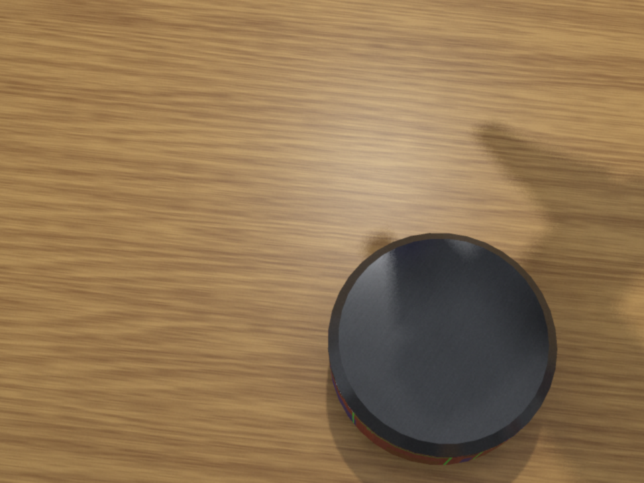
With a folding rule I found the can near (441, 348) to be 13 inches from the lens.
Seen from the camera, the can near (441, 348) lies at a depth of 13 inches.
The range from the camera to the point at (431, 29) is 17 inches.
